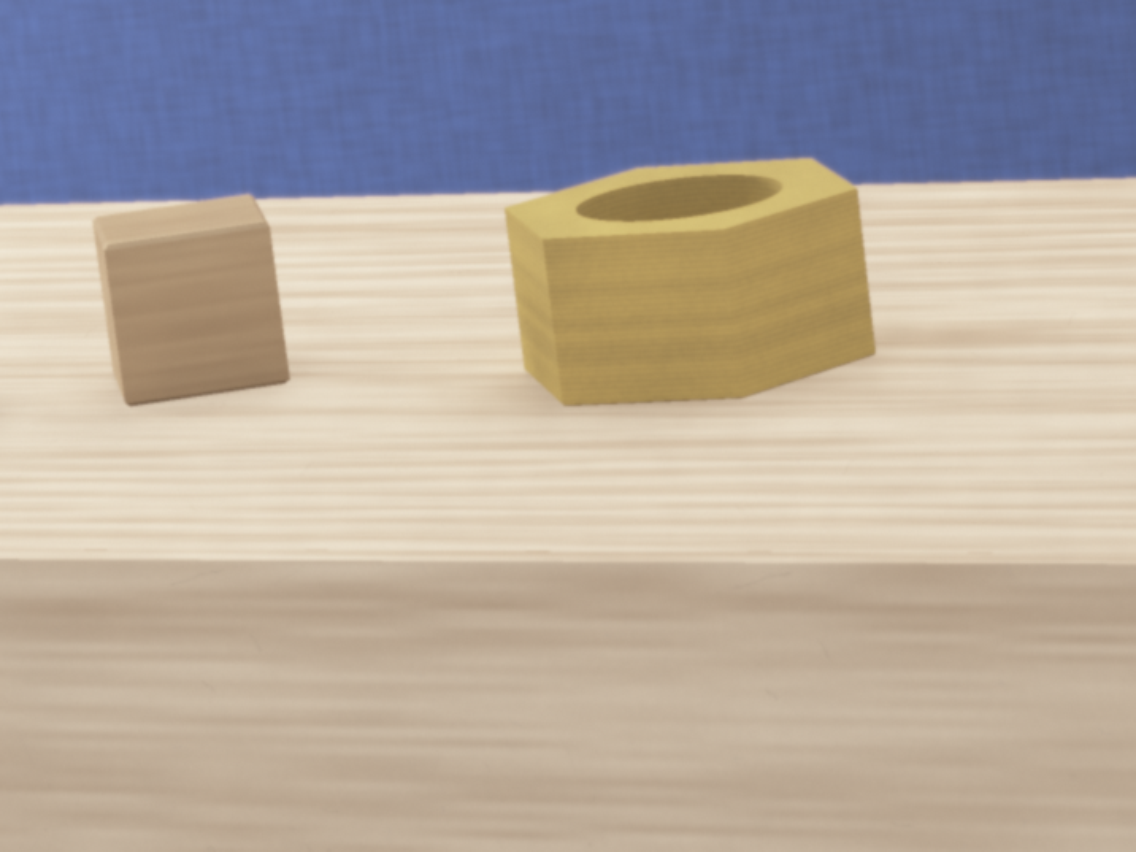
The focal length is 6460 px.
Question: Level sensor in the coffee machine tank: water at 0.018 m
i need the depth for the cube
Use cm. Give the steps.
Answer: Real size ≈ 2.1 cm
Opposite edges: (106, 312), (277, 288)
Apparent size = √((277 - 106)² + (312 - 288)²) = 173 px
Distance from the camera = focal length · real size / apparent size = 6460 · 2.1 / 173 = 78.4 cm
